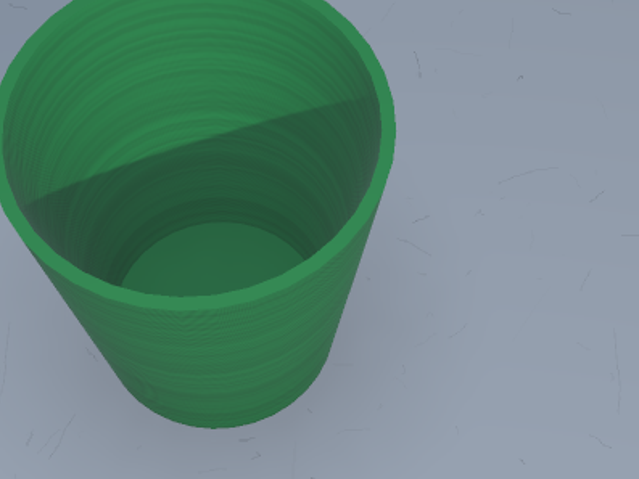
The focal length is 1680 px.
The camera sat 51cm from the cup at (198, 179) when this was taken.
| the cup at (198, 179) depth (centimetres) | 51 |
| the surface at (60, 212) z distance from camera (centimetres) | 46 |
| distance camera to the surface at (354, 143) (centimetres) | 45 |
